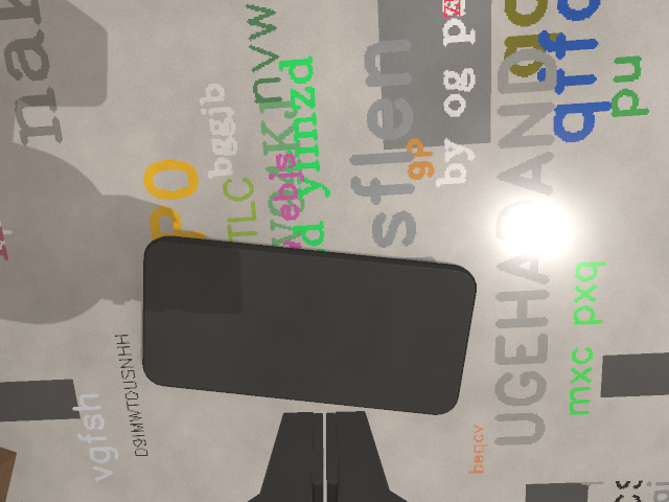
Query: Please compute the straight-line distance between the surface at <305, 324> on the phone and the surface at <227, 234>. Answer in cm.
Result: 5.7
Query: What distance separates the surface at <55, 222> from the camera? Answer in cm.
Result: 21
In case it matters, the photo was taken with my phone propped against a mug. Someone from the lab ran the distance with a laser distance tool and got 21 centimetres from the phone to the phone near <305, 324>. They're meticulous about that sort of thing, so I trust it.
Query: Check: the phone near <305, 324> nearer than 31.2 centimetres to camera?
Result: yes
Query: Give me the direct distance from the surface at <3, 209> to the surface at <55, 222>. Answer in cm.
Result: 2.6
